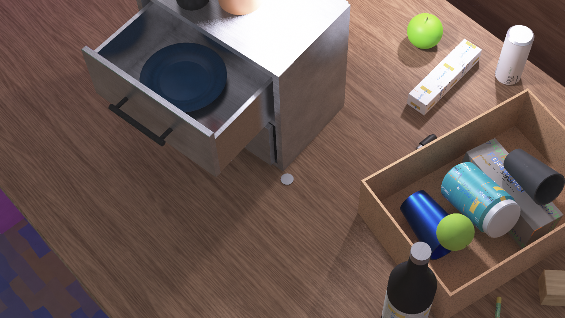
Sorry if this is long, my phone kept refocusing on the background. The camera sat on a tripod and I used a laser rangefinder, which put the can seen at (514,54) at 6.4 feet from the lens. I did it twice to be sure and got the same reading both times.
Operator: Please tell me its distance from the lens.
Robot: It's 6.4 feet away.
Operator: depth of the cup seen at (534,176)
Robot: It's 5.6 feet away.
